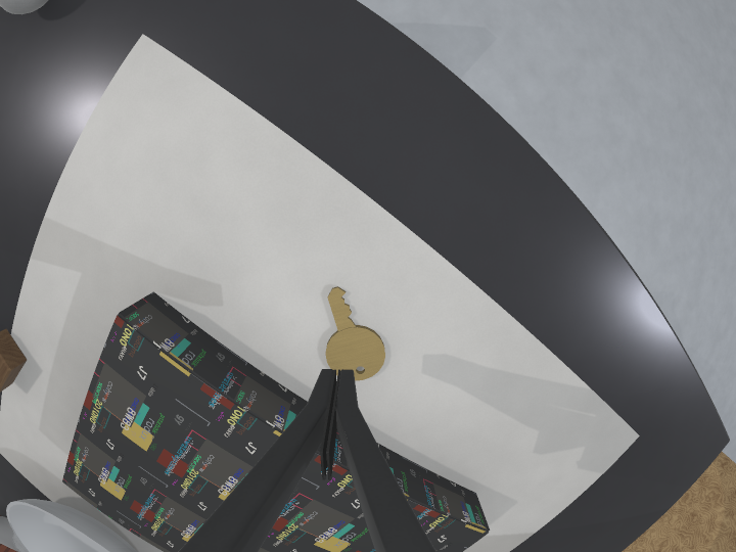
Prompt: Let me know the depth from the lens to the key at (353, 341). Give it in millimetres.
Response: 162 mm

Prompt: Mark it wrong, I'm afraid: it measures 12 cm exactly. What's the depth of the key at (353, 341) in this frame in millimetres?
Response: 120 mm

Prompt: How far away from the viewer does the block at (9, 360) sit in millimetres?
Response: 111 mm

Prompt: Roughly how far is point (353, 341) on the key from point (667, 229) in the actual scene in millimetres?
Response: 814 mm

